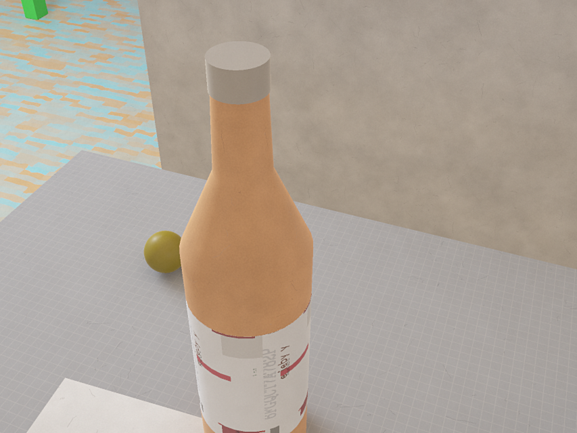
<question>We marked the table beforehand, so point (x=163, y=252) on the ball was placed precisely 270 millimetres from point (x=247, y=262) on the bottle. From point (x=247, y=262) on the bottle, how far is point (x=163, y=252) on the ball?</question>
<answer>270 millimetres</answer>
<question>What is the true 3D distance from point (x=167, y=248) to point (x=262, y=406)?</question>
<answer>225 millimetres</answer>
